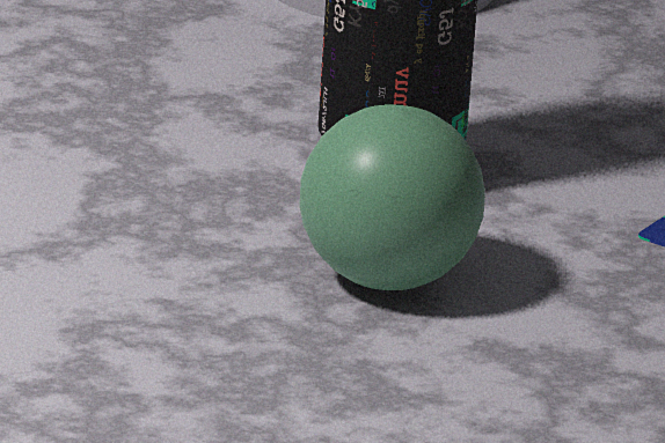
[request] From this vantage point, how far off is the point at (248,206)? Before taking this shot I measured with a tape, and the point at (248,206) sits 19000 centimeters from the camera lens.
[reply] That 19000 centimeters doesn't fit this picture. I'd estimate 122.1 centimeters.
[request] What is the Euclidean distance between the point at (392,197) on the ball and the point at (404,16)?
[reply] 8.7 centimeters.
